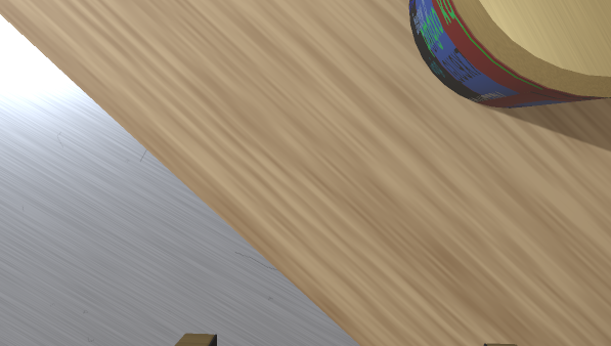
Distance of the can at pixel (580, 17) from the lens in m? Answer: approx. 0.132 m
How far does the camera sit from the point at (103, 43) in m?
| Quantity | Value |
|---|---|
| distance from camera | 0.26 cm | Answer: 0.26 cm can't be right. It looks like about 0.255 m.
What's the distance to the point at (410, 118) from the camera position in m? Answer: approx. 0.245 m
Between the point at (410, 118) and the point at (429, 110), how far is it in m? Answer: approx. 0.008 m
